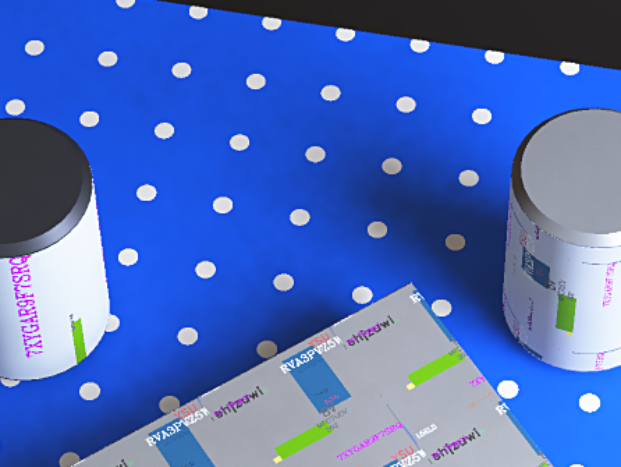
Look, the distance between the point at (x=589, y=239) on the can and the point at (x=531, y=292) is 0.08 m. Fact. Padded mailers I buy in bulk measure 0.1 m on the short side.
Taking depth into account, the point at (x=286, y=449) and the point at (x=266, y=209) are 0.22 m apart.
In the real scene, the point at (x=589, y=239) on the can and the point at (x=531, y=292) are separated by 0.08 m, point to point.
